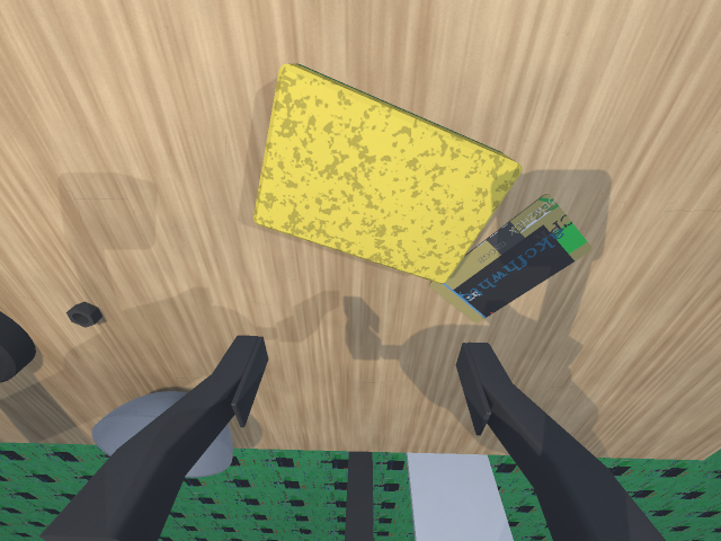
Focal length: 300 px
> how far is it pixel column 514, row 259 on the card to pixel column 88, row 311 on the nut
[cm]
29.3
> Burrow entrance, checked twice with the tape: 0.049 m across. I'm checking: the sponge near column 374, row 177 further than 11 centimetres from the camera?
Yes.
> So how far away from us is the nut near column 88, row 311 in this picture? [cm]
21
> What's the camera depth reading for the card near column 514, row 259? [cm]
18.6
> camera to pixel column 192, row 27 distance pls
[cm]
12.4
